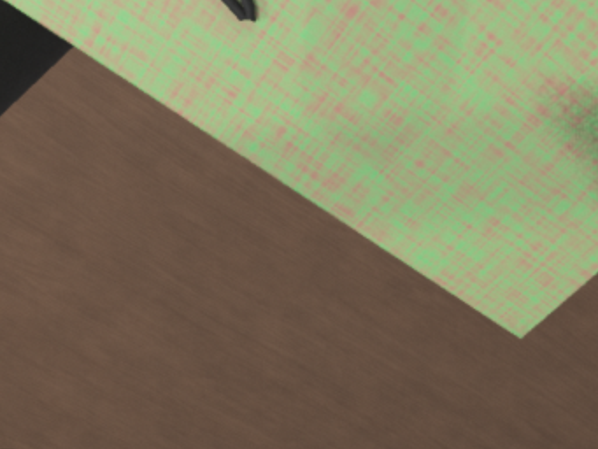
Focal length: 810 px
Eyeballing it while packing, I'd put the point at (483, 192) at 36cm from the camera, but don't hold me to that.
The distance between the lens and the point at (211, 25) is 39cm.
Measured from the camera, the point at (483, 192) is 42cm away.
